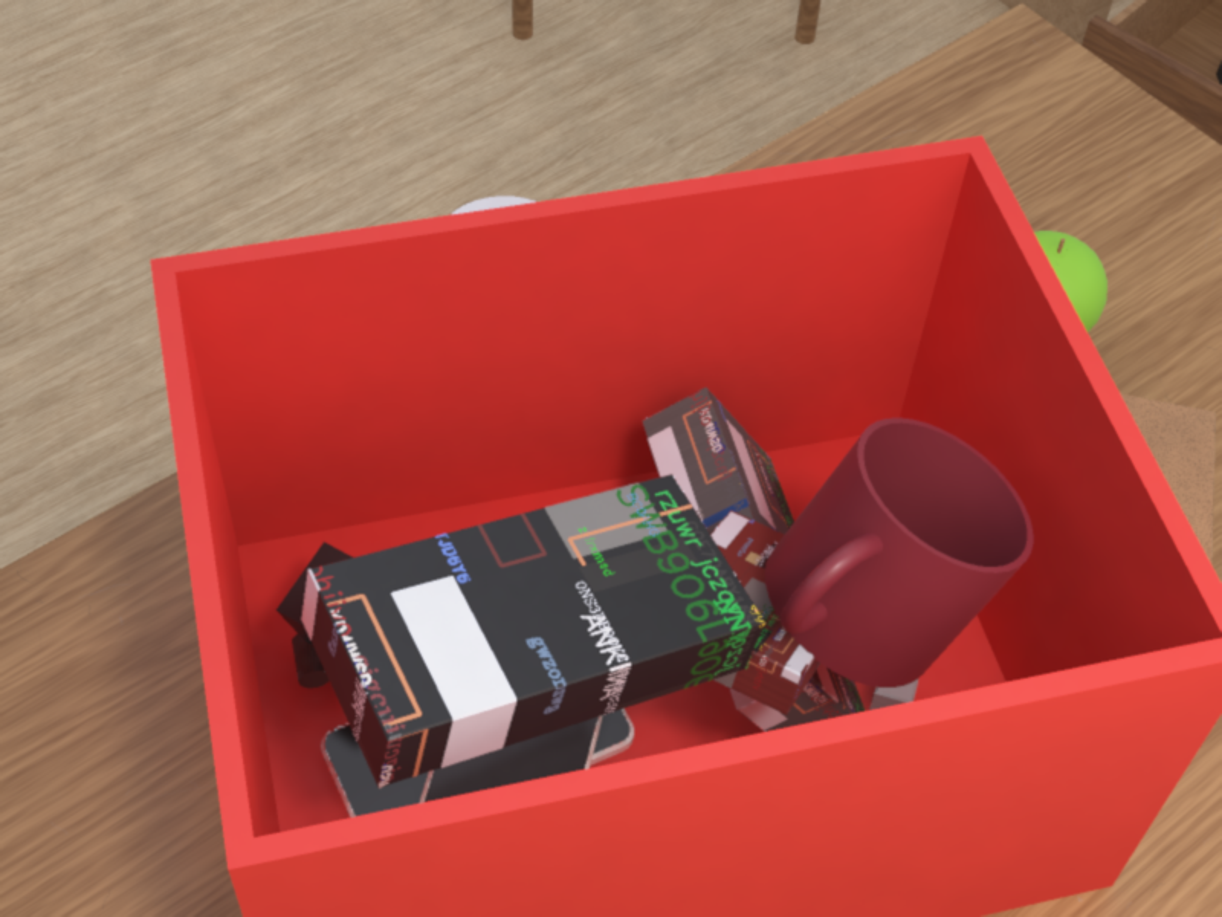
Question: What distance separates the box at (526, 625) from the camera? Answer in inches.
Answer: 28.5 inches.

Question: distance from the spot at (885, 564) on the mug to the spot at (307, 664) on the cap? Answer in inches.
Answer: 12.6 inches.

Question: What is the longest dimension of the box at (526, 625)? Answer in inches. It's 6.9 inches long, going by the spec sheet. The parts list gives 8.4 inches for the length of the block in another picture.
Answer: 6.9 inches.

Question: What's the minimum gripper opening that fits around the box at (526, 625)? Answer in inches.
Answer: 3.6 inches.

